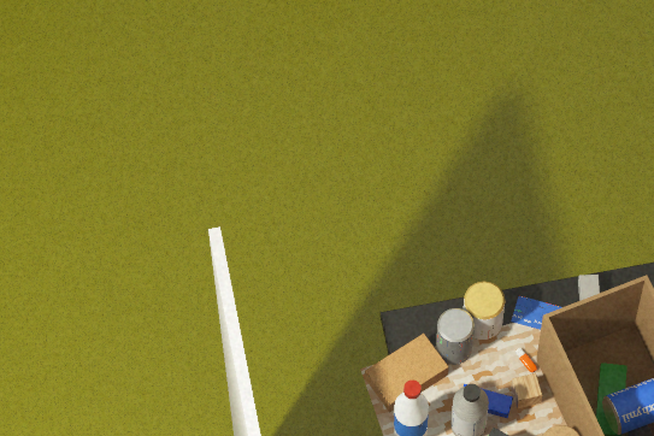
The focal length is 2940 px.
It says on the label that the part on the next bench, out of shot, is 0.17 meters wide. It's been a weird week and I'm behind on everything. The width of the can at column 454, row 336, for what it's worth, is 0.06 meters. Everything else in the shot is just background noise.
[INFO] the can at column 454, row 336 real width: 0.06 meters
